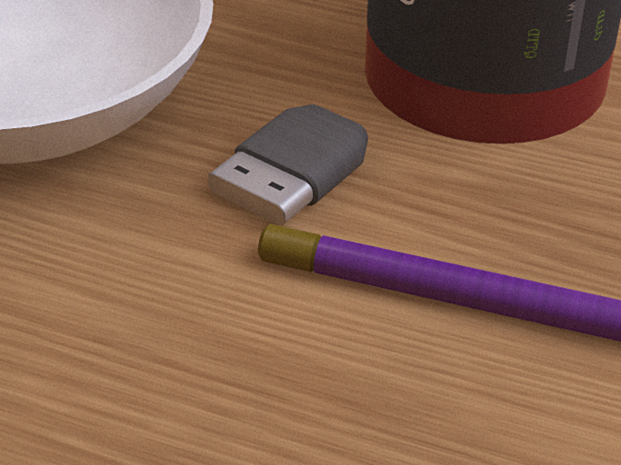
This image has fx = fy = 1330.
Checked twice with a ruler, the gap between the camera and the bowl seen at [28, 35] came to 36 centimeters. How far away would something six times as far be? 216 centimeters
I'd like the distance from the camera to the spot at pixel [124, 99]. 29.7 centimeters
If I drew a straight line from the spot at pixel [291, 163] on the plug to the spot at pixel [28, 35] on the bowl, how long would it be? 9.5 centimeters
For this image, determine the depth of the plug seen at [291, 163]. 31 centimeters
